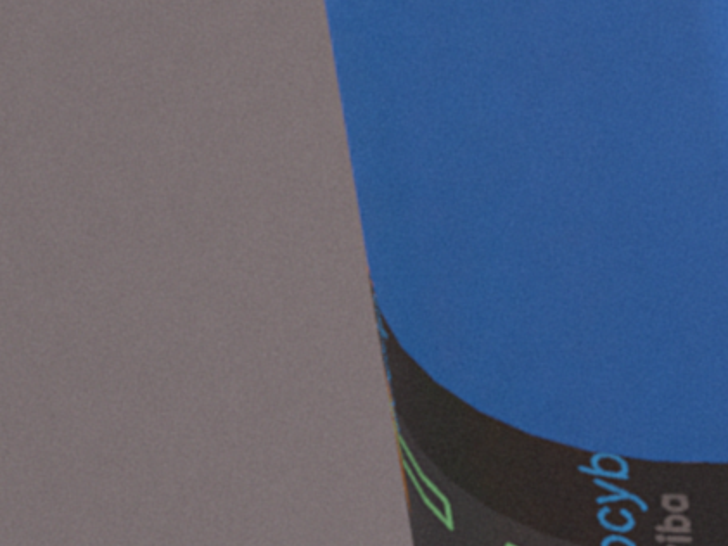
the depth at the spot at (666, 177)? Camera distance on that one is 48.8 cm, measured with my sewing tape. 48.8 cm
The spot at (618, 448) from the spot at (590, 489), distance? Approx. 1 cm
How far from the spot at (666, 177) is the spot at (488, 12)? Approx. 3 cm
